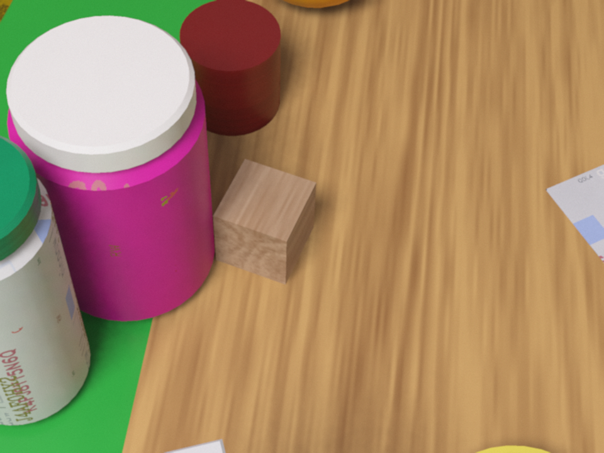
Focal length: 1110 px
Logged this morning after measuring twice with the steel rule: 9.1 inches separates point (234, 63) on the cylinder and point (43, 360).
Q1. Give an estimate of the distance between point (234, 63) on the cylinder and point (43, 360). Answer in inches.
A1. 9.1

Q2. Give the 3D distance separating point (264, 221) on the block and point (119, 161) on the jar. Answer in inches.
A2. 5.2

